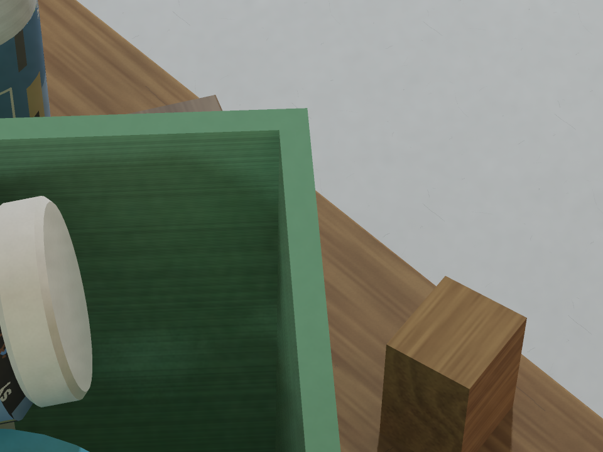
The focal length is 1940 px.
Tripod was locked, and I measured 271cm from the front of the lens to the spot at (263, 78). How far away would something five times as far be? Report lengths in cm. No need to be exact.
That comes to 1355cm.
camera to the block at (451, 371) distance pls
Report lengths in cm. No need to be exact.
Relative to the camera, the block at (451, 371) sits at a depth of 88cm.
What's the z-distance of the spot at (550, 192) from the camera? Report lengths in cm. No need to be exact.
Measured from the camera, the spot at (550, 192) is 257cm away.
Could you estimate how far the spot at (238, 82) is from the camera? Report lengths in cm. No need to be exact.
The camera is separated from the spot at (238, 82) by 270cm.
